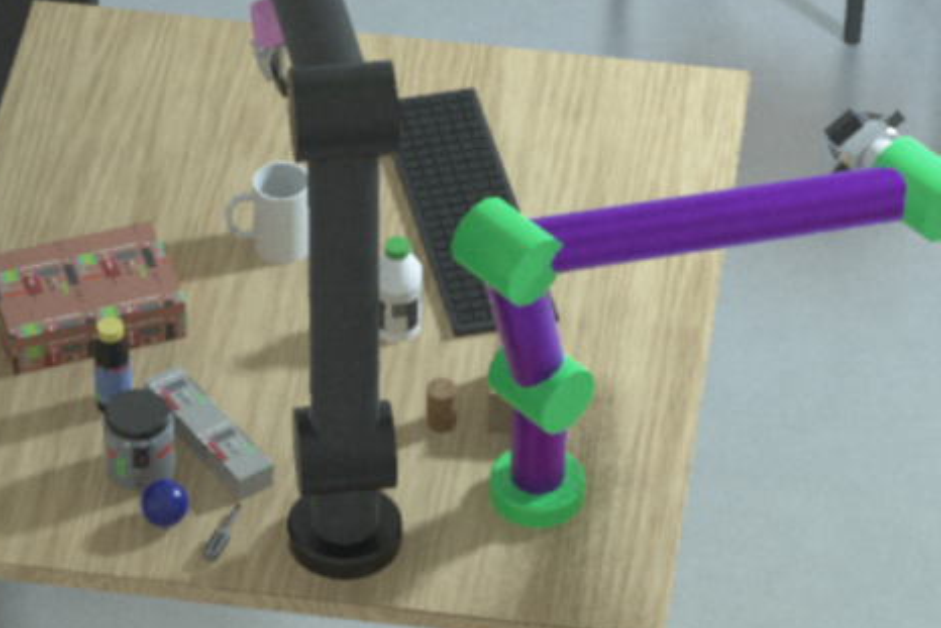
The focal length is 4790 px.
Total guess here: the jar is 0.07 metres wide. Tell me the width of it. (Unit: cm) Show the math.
Distance from the camera: about 555.4 cm
Edges: (103, 440), (172, 437)
Size in the image = sqrt((172 - 103)^2 + (440 - 437)^2) = 69 px
Actual size = distance from the camera * size in the image / focal length = 555.4 * 69 / 4790 = 8.0 cm
